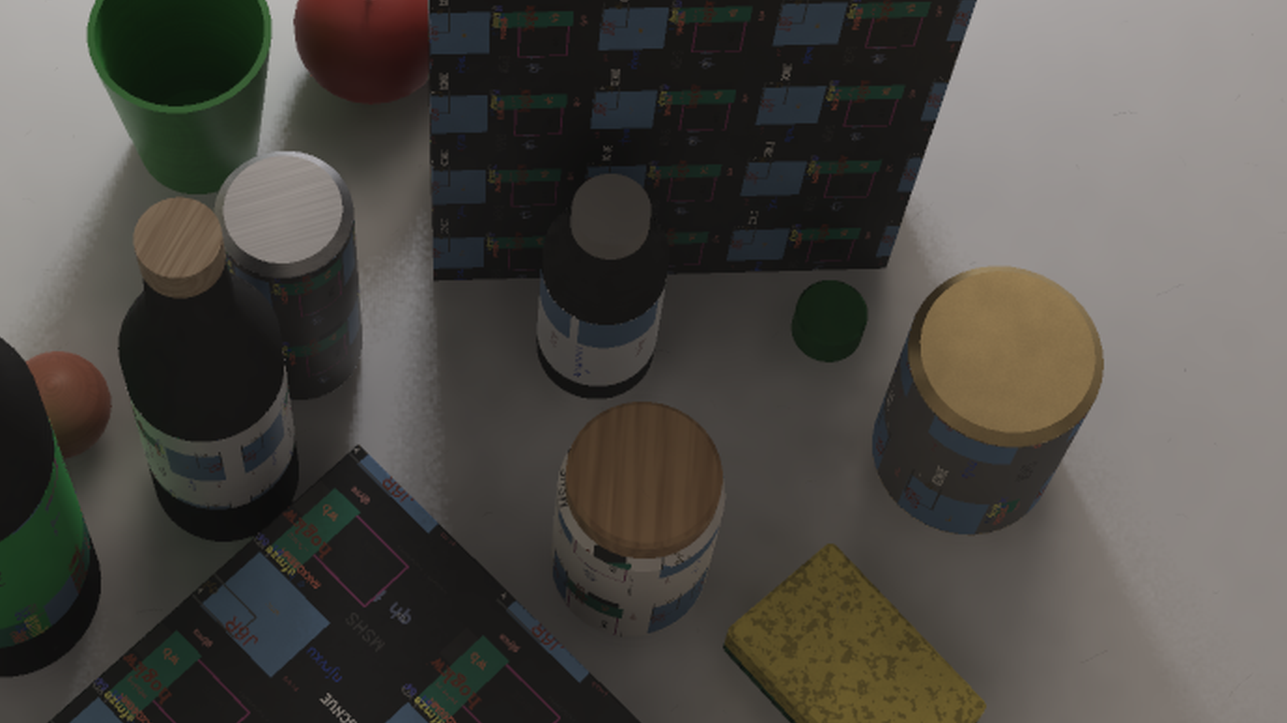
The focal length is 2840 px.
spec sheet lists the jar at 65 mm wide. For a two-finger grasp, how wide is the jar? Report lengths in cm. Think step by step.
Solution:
Physical size ≈ 6.5 cm (given)
So the width is 6.5 cm.
